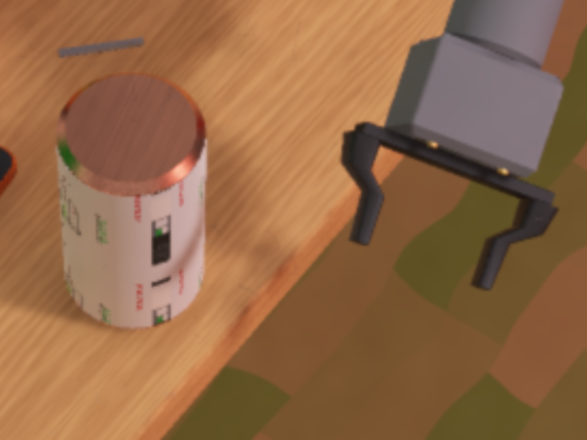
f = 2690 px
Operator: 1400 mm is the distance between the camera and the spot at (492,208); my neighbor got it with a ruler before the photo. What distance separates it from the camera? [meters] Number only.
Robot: 1.4
